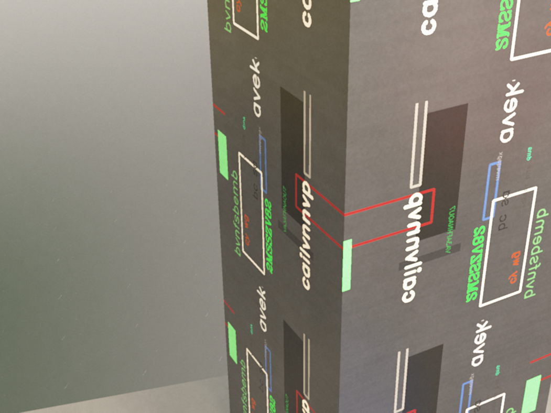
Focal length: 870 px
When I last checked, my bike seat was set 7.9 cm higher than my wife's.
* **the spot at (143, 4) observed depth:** 382.3 cm
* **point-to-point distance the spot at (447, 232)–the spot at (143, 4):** 377.9 cm
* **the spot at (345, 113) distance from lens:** 17.5 cm
